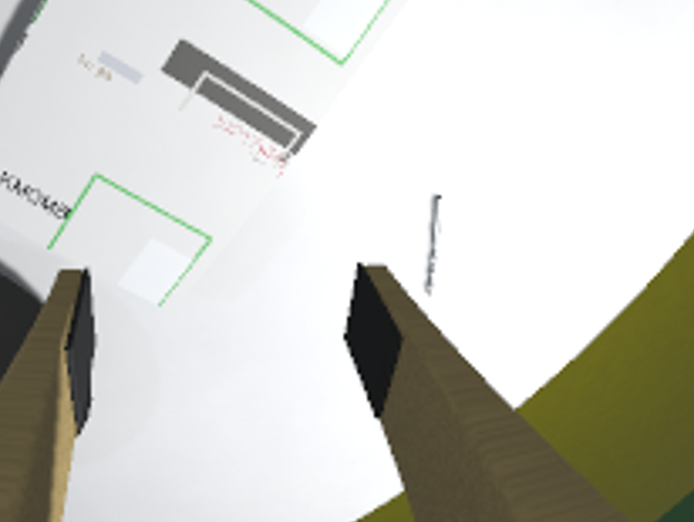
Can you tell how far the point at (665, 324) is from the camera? 212.3cm
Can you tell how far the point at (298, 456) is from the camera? 39.8cm
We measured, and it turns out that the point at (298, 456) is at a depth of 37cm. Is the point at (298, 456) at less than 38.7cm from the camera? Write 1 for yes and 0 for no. 1
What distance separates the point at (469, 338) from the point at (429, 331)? 27.8cm
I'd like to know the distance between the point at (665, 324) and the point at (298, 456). 203.1cm
